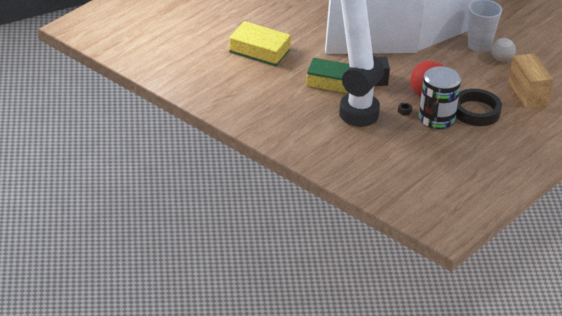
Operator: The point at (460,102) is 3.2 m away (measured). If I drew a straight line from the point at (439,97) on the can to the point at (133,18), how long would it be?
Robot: 0.68 m.
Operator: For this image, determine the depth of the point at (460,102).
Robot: 3.2 m.
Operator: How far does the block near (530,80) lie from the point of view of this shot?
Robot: 3.18 m.
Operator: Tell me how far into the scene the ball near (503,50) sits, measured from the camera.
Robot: 3.3 m.
